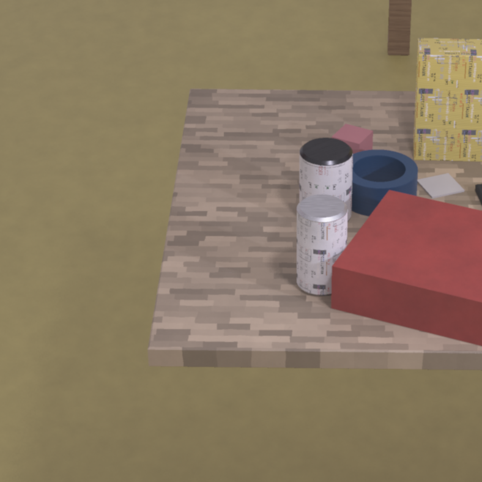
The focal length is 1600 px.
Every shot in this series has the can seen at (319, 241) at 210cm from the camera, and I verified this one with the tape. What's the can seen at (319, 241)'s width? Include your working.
Distance from the camera ≈ 210.0 cm (given)
Edges: (296, 245), (346, 245)
Size in pixels = 346 - 296 = 50 px
Actual size = distance from the camera · size in pixels / focal length = 210.0 · 50 / 1600 = 6.6 cm
